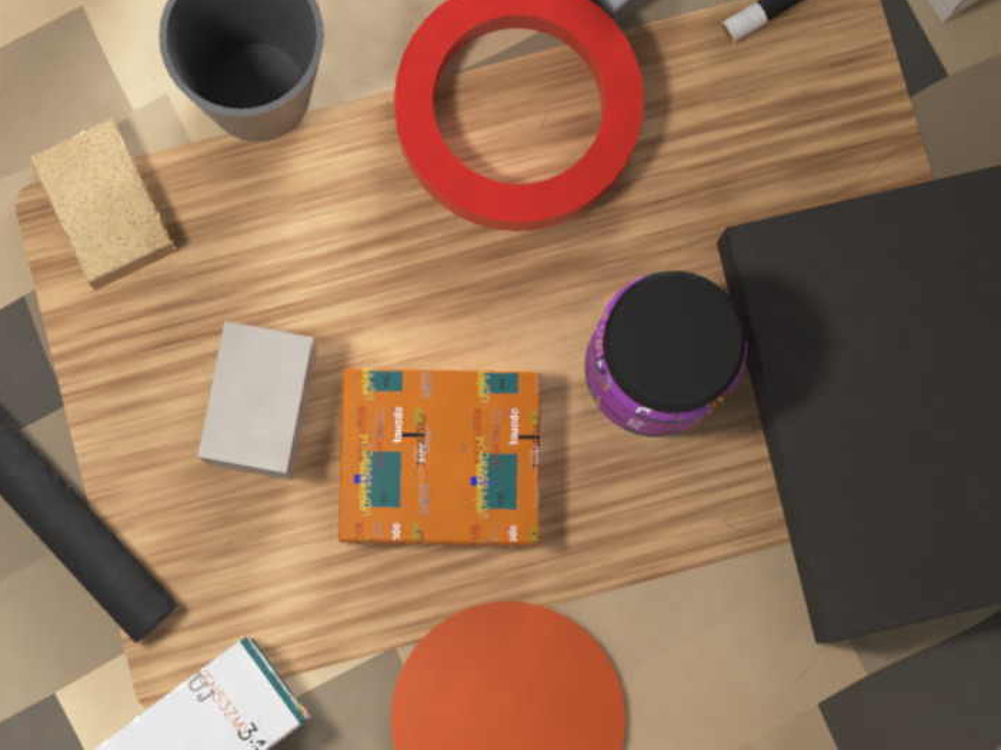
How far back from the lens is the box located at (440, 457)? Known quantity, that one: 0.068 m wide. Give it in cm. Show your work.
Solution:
Real size ~ 6.8 cm (your figure)
Edge pixels: (340, 455), (538, 459)
Apparent size = sqrt((538 - 340)**2 + (459 - 455)**2) = 198 px
Focal length ~ 2530 px
Distance from the camera = focal length * real size / apparent size = 2530 * 6.8 / 198 = 86.9 cm
